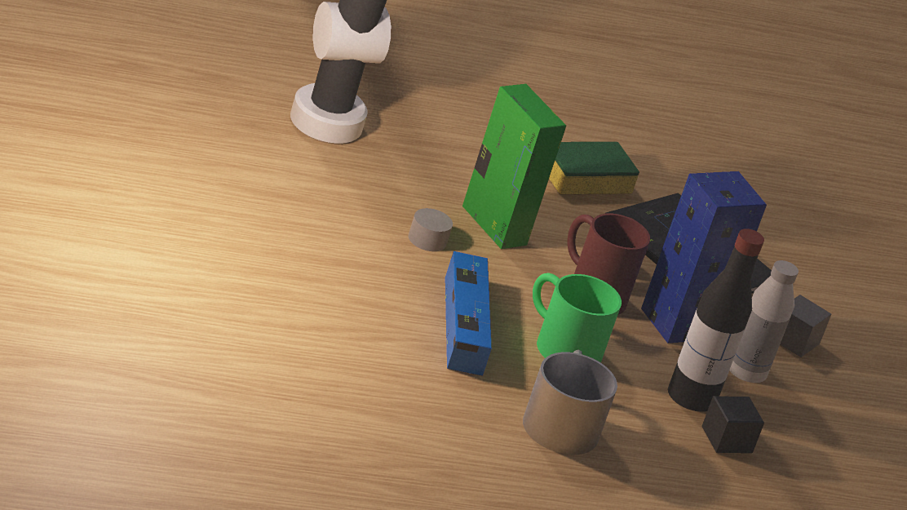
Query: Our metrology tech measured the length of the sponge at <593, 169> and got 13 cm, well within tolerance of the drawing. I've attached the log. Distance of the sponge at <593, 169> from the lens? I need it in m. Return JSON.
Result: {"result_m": 4.69}
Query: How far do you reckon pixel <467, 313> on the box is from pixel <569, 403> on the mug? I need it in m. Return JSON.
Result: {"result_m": 0.24}
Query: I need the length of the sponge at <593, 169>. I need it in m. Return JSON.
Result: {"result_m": 0.13}
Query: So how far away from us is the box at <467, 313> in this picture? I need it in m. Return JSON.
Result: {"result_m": 4.28}
